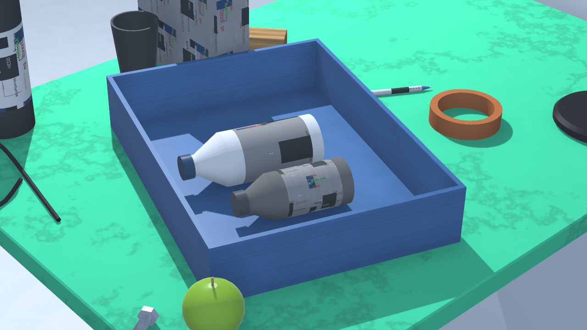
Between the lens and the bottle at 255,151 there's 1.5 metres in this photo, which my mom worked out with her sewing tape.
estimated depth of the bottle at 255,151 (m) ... 1.5
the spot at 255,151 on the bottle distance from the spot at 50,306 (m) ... 1.498
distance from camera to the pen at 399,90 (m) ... 1.774
